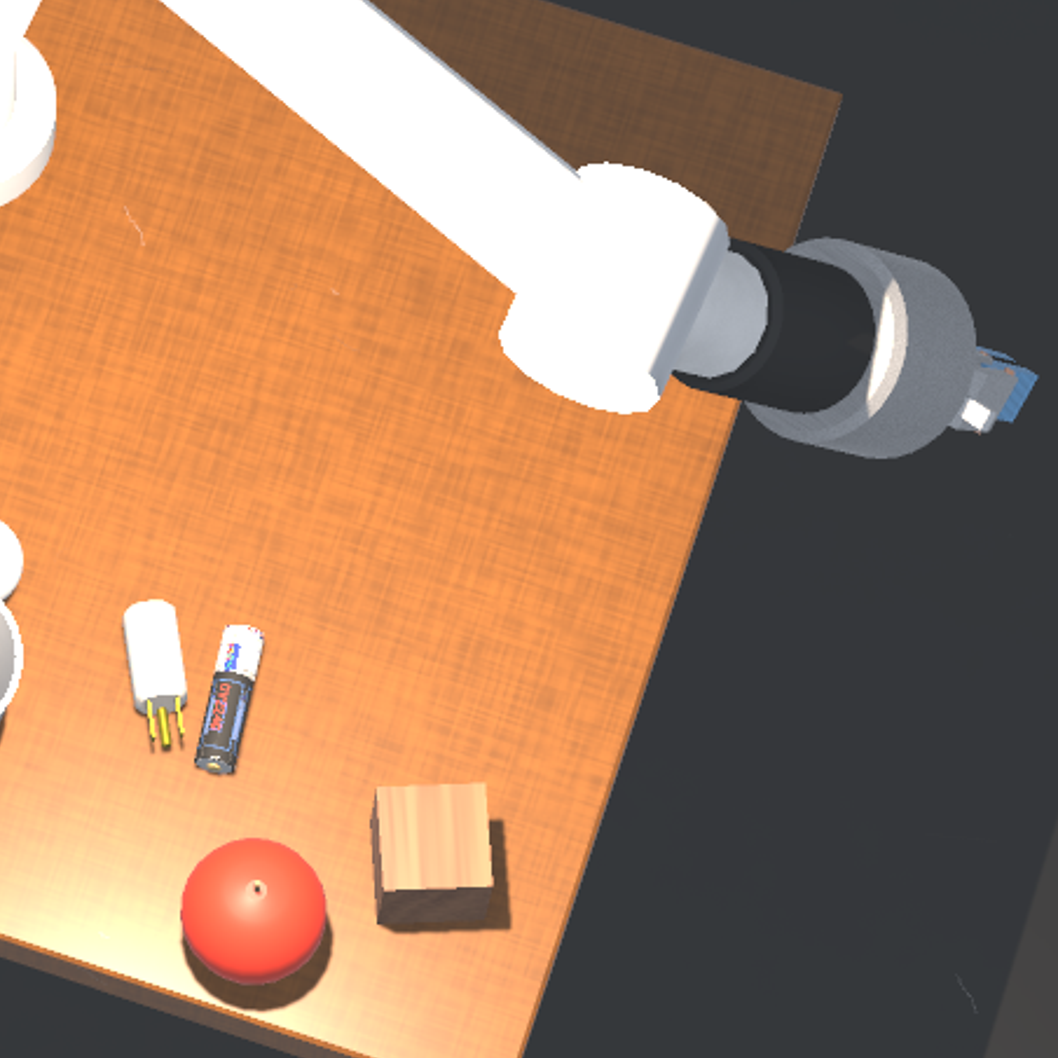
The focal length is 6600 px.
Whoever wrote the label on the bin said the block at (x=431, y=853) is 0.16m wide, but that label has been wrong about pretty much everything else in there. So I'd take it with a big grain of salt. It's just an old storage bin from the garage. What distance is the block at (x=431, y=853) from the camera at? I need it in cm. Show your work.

Physical span ≈ 5.0 cm
Opposite edges: (374, 856), (488, 850)
Span in the image = √((488 - 374)² + (856 - 850)²) = 114 px
Depth = focal length · physical span / span in the image = 6600 · 5.0 / 114 = 289.5 cm
